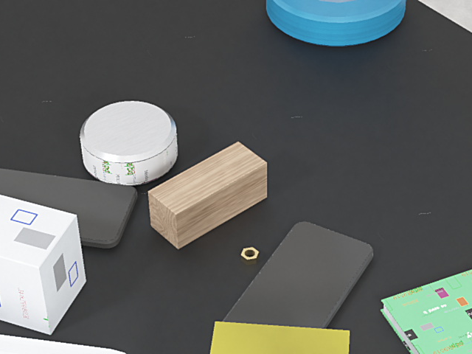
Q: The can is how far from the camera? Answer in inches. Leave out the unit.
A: 41.7
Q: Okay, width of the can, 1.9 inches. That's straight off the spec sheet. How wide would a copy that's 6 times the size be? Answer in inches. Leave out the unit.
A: 11.4
